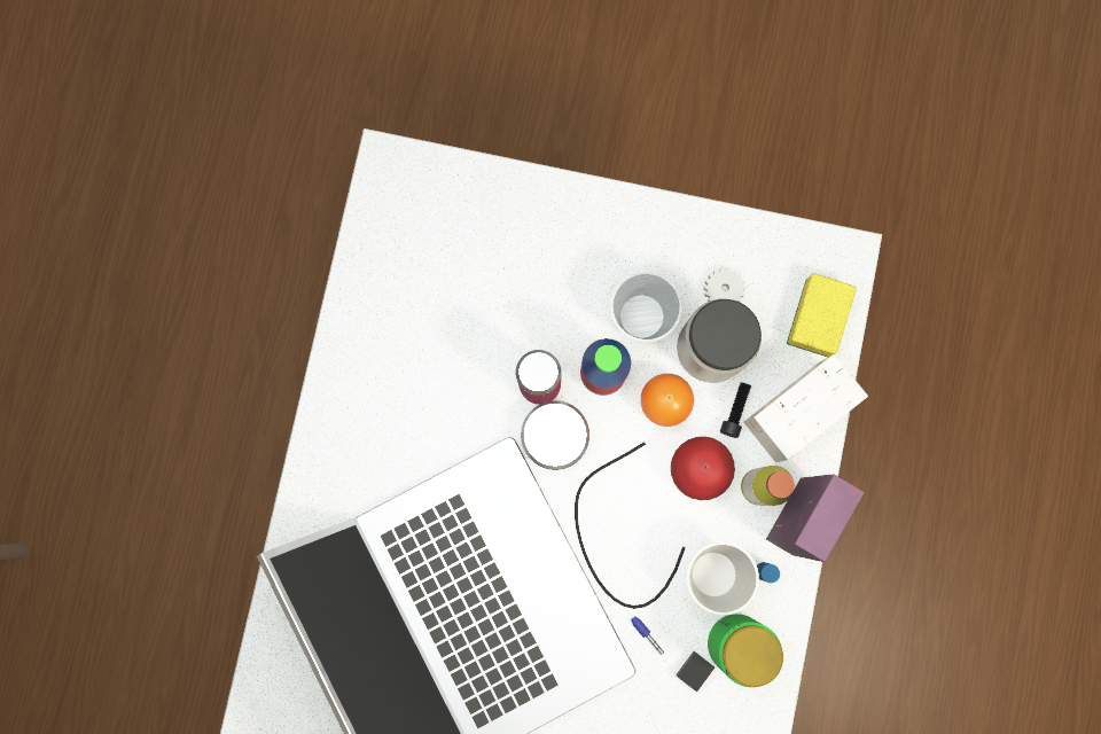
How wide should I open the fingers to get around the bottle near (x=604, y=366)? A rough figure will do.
about 6 centimetres

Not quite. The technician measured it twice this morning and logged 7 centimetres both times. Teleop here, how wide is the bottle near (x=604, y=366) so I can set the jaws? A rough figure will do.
7 centimetres

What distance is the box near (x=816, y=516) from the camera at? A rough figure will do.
about 157 centimetres

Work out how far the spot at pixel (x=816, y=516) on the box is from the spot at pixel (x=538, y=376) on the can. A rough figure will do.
about 42 centimetres

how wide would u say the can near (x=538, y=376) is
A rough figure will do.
about 6 centimetres

